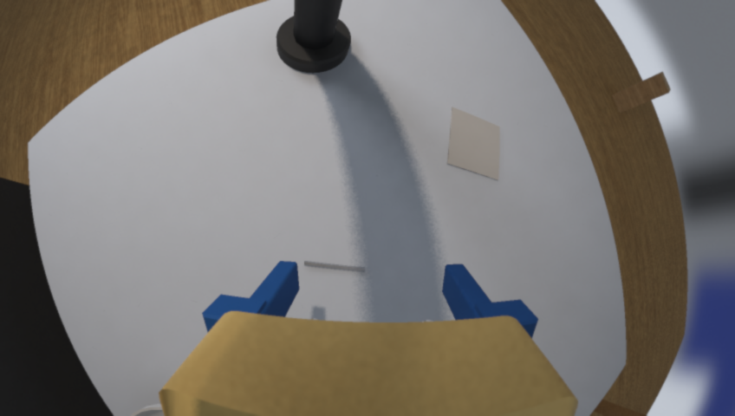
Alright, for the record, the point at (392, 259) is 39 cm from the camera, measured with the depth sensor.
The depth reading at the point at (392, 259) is 39 cm.
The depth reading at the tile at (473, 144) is 44.4 cm.
